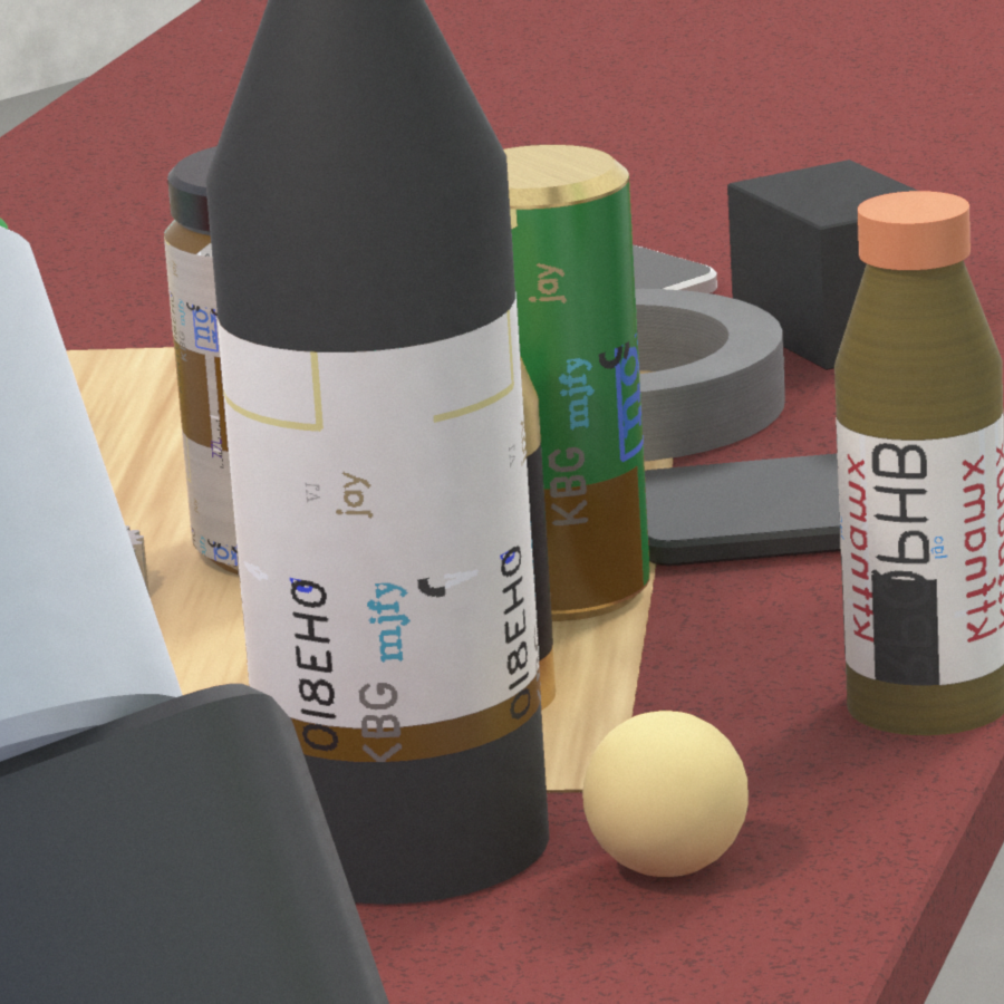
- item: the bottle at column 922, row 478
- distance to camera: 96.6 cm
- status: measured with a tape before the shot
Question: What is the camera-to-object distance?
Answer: 96.6 cm.

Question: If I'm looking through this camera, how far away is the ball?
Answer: 90.8 cm.

